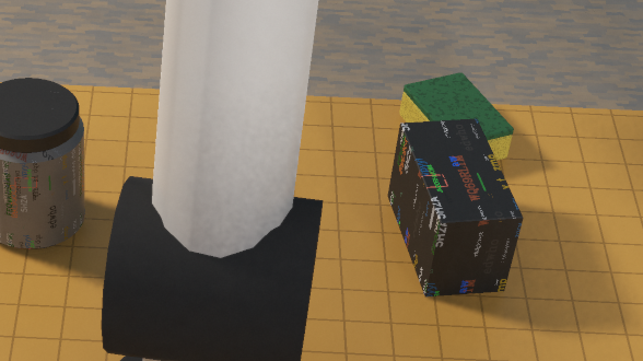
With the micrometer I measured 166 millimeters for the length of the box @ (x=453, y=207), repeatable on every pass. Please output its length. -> 166 millimeters
